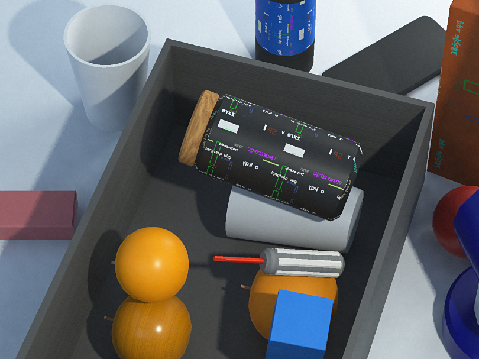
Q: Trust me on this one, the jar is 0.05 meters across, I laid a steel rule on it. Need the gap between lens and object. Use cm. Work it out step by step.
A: Actual size ≈ 5.0 cm (as stated)
Endpoints: (256, 193), (285, 115)
Apparent size = √((285 - 256)² + (193 - 115)²) = 83 px
Focal length ≈ 1650 px
Depth = focal length × actual size / apparent size = 1650 × 5.0 / 83 = 99.4 cm
